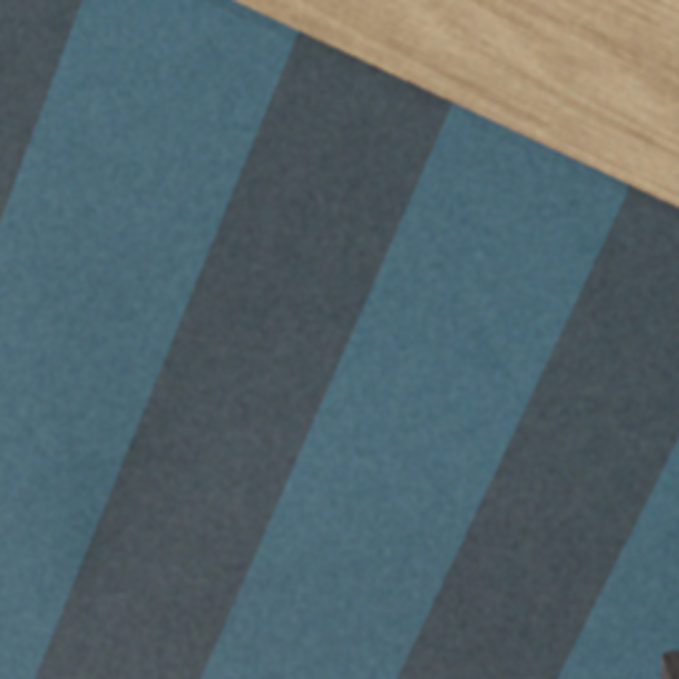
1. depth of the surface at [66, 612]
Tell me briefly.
The surface at [66, 612] has a depth from the camera of 7 inches.
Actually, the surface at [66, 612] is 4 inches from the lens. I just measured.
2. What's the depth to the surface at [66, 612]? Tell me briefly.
Along the camera's viewing axis, the surface at [66, 612] is 4 inches out.
